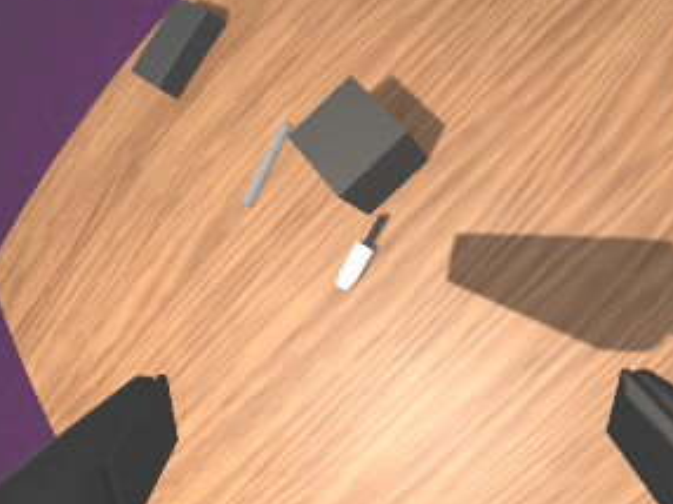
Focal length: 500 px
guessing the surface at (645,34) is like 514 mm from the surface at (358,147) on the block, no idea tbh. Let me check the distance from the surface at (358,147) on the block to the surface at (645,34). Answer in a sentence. It's about 168 mm.
